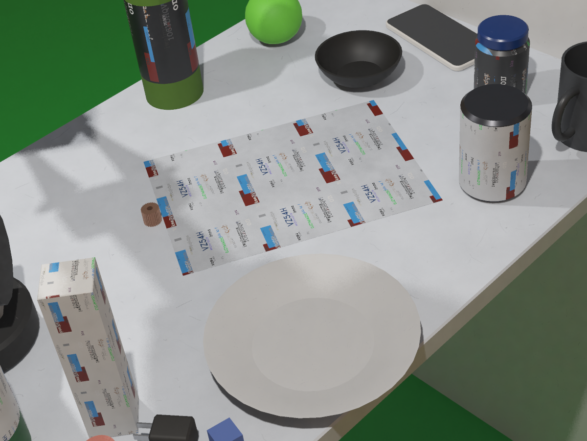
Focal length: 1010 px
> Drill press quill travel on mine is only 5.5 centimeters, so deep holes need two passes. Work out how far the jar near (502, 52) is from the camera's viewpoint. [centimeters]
118.3 centimeters
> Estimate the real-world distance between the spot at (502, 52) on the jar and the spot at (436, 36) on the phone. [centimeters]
18.5 centimeters
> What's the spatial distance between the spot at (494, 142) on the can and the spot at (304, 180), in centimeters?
23 centimeters
